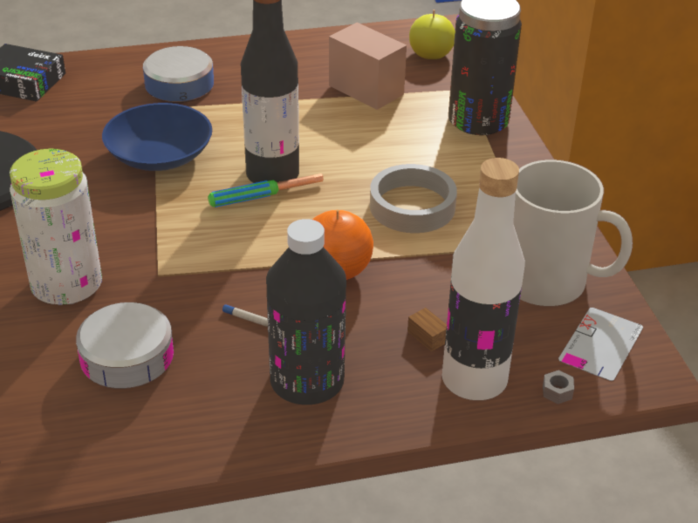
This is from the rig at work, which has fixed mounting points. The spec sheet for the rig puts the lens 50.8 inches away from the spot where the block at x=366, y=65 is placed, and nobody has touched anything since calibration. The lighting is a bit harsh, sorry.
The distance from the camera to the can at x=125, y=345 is 38 inches.
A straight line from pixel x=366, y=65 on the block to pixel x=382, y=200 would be 8.6 inches long.
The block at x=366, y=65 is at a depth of 50.8 inches.
